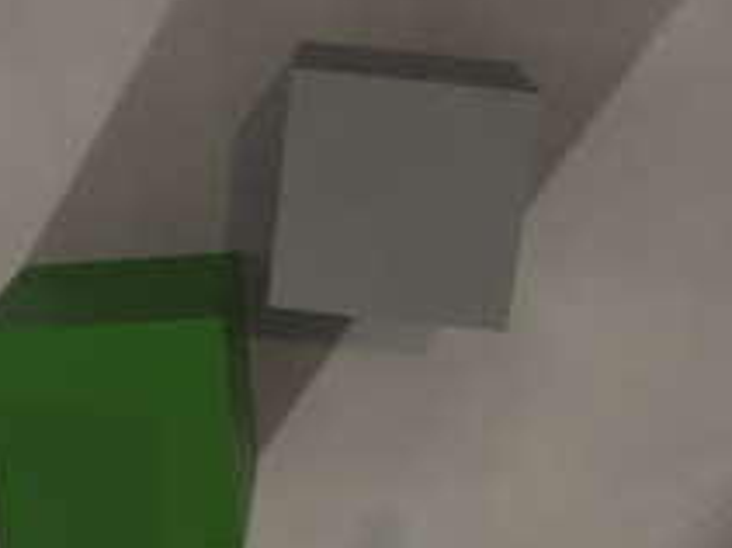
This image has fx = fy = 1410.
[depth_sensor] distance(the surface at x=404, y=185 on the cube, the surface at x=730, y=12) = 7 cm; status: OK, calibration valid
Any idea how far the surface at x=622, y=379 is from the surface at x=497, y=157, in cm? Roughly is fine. around 7 cm
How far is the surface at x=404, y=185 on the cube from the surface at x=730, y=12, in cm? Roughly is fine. 7 cm
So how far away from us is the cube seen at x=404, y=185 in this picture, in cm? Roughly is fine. around 21 cm
